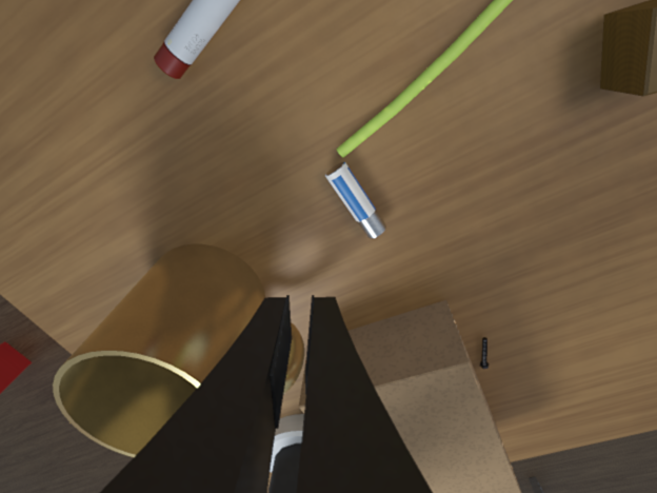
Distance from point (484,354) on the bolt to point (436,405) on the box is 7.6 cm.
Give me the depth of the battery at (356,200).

21.7 cm.

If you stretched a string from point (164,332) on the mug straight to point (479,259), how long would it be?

20.2 cm.

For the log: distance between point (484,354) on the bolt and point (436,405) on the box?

7.6 cm.

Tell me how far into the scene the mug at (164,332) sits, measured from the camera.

18.1 cm.

